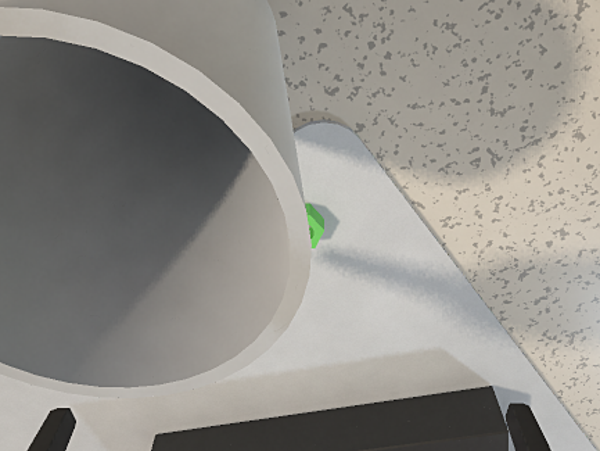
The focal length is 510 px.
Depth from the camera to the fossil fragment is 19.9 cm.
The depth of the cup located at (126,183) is 13 cm.
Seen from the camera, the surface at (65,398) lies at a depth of 27 cm.
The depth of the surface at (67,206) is 11.4 cm.
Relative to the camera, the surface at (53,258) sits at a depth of 10.5 cm.
